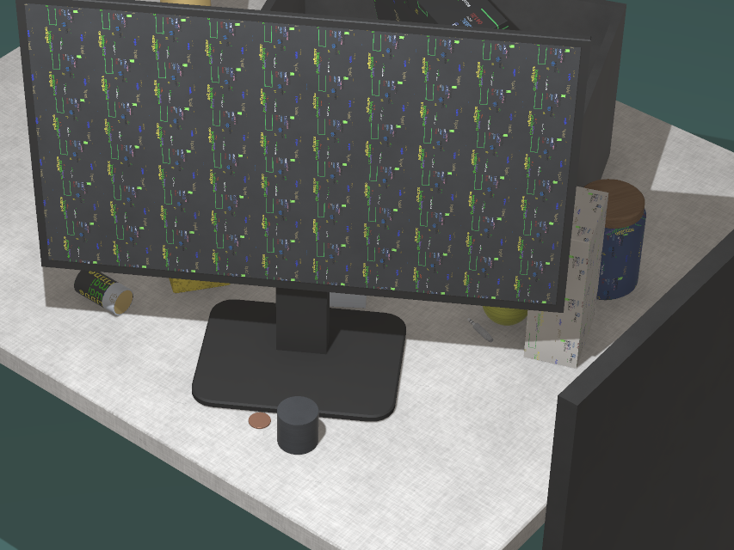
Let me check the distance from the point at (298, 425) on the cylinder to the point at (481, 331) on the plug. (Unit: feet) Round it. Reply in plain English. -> Close to 1 foot.
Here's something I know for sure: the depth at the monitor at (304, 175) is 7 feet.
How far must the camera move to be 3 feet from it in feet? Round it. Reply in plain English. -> That comes to 4 feet.
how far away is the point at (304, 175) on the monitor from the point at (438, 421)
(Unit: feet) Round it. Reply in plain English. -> It comes to 1 foot.
